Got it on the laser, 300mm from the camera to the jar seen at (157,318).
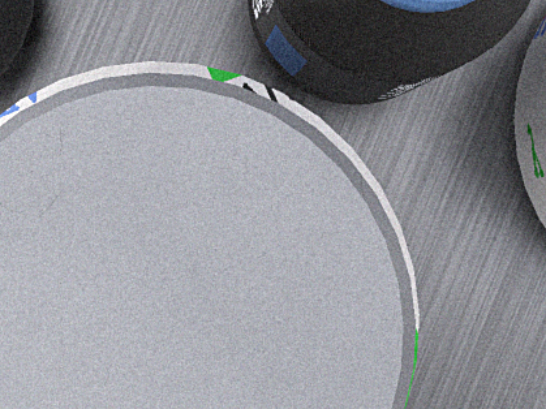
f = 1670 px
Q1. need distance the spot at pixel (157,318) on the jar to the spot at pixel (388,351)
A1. approximately 42mm

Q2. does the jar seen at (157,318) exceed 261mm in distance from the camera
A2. yes

